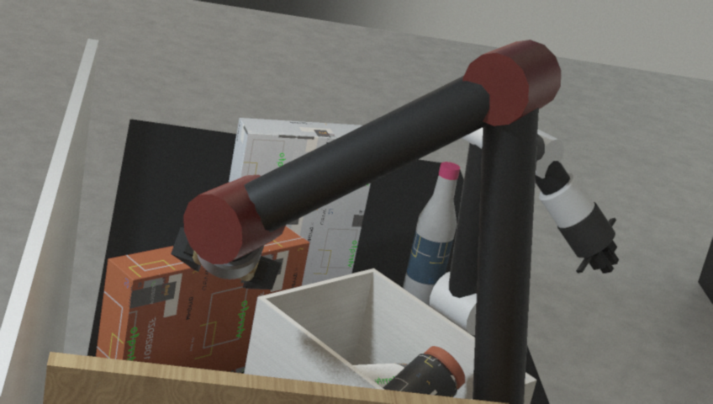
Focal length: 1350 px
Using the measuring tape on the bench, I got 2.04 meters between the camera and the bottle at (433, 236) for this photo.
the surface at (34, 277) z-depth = 1.68 meters
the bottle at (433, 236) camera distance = 2.04 meters
